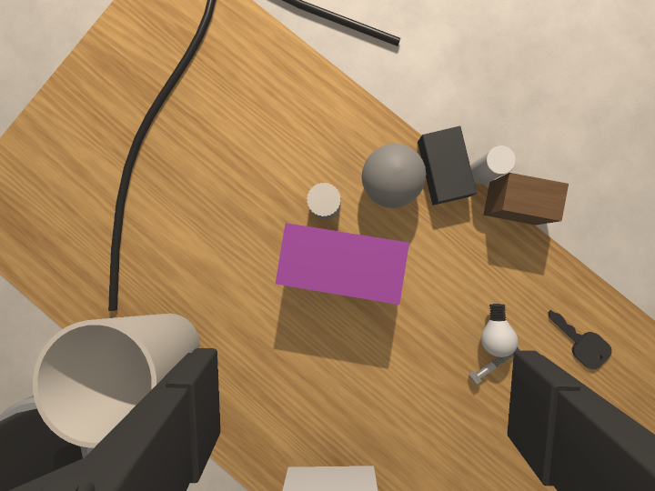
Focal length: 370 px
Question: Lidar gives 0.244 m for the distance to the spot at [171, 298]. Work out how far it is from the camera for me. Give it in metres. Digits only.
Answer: 0.244

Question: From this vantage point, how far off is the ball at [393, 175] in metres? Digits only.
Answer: 0.203

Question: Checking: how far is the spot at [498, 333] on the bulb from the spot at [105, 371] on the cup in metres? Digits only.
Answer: 0.23

